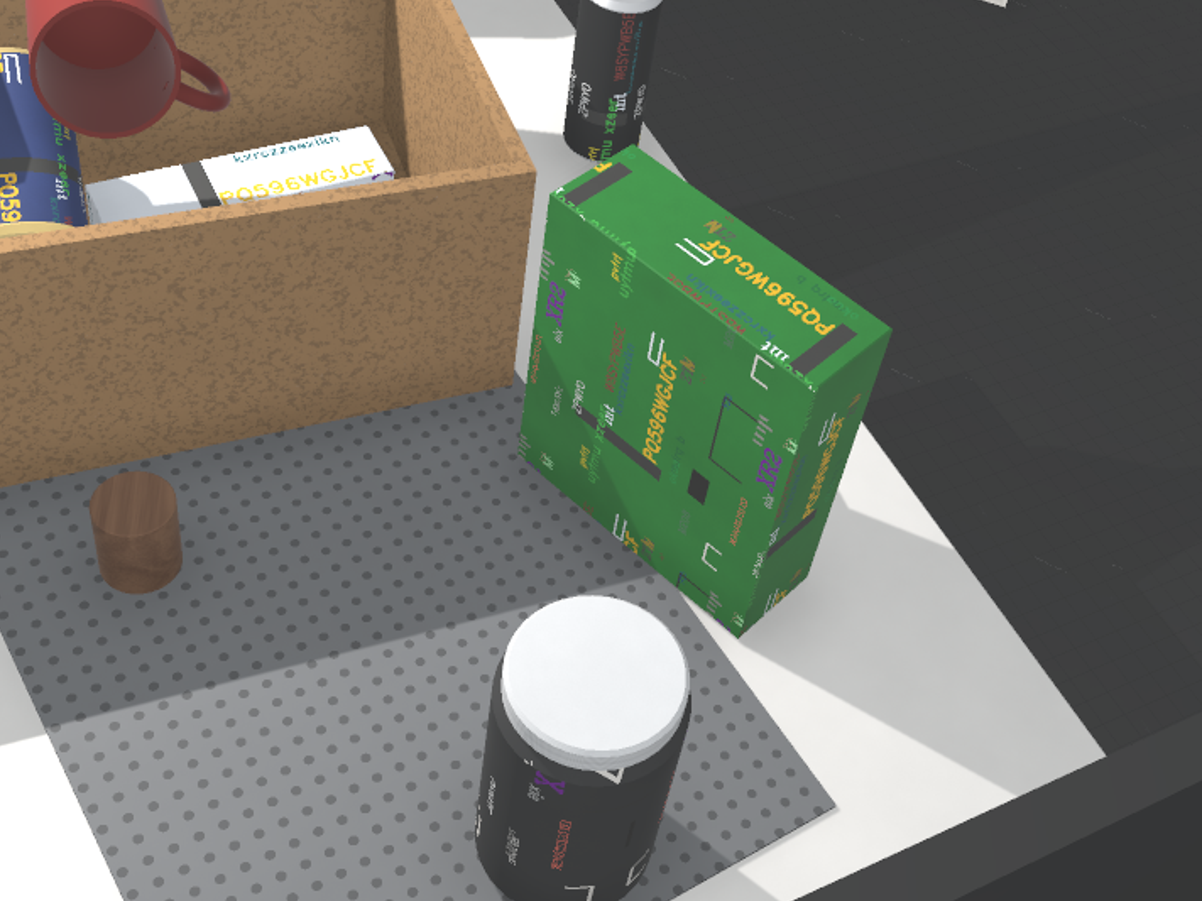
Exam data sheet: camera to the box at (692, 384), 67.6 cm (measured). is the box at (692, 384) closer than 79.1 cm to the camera Yes
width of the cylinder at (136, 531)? 3.3 cm
